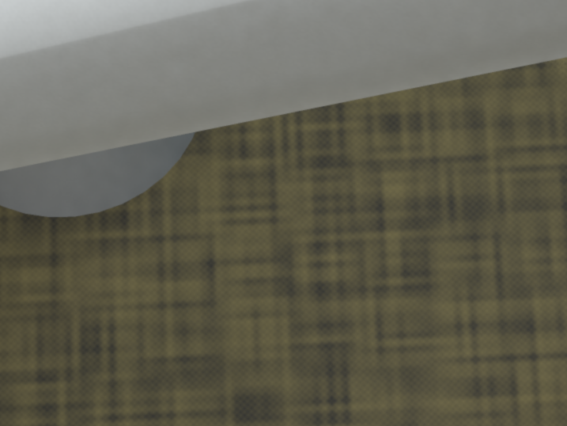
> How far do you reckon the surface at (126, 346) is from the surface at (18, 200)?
From the surface at (126, 346) to the surface at (18, 200) it is 57 mm.
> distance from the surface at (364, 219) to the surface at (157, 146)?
The straight-line distance between the surface at (364, 219) and the surface at (157, 146) is 69 mm.
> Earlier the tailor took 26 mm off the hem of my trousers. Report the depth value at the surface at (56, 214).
Relative to the camera, the surface at (56, 214) sits at a depth of 915 mm.
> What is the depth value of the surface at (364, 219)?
The z-distance from the camera to the surface at (364, 219) is 912 mm.
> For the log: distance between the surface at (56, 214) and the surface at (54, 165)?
The 3D distance between the surface at (56, 214) and the surface at (54, 165) comes to 39 mm.
